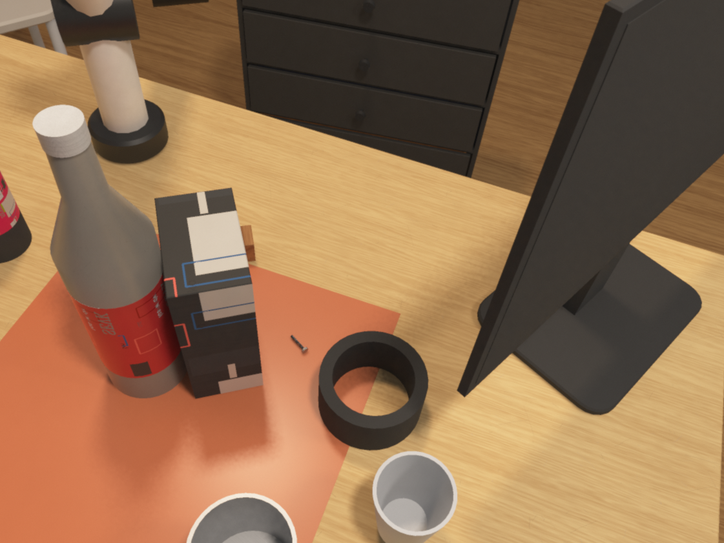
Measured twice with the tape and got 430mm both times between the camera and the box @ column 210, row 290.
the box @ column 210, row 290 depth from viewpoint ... 430mm
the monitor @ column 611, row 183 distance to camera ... 346mm
